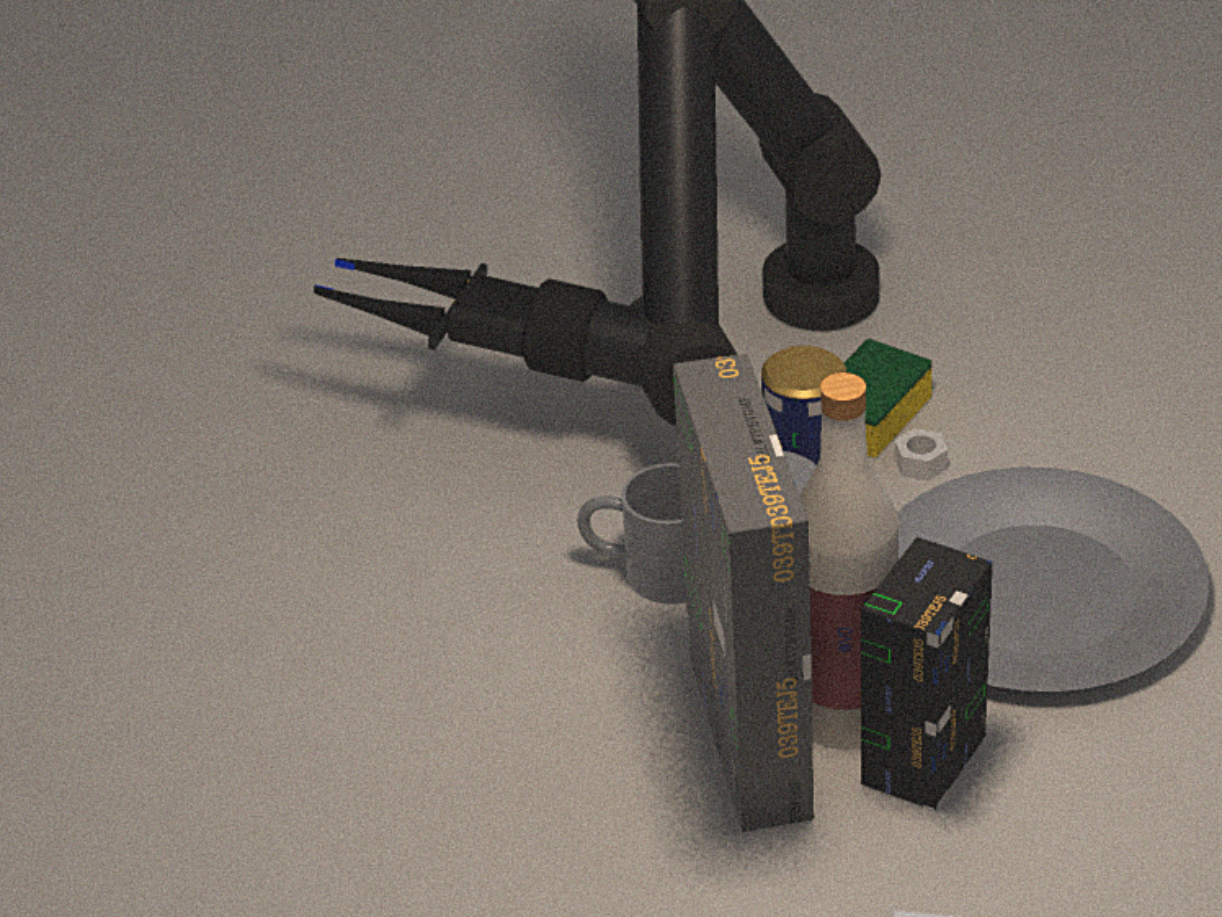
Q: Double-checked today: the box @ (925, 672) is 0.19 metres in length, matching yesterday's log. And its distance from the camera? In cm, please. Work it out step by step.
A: Actual size = 19.0 cm (as stated)
Endpoints: (918, 804), (929, 541)
Size in the image = √((929 − 918)² + (804 − 541)²) = 263 px
Focal length ≈ 2800 px
Depth = focal length × actual size / size in the image = 2800 × 19.0 / 263 = 202.3 cm
